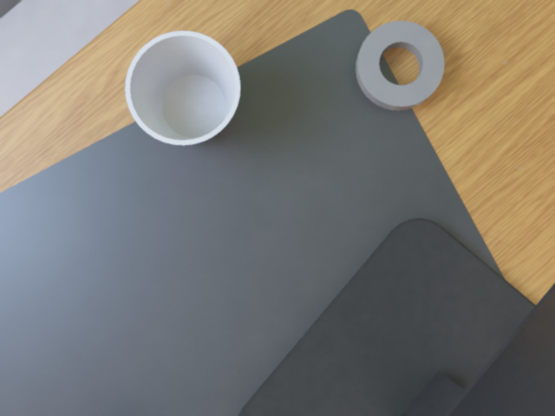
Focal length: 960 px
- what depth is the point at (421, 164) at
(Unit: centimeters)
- Around 71.1 centimetres.
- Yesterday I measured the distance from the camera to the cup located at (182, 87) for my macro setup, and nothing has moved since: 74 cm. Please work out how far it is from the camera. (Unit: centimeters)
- I'll go with the given 74 centimetres.
